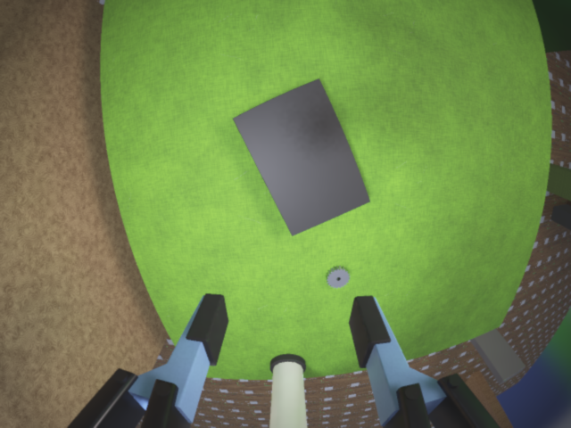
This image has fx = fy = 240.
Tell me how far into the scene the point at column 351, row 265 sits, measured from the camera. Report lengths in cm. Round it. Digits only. 42
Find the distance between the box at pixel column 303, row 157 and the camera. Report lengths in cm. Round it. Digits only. 33
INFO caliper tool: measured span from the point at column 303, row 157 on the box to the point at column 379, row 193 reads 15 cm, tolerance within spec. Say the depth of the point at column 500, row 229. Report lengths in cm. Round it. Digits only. 42
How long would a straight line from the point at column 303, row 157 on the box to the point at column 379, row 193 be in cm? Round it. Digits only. 15
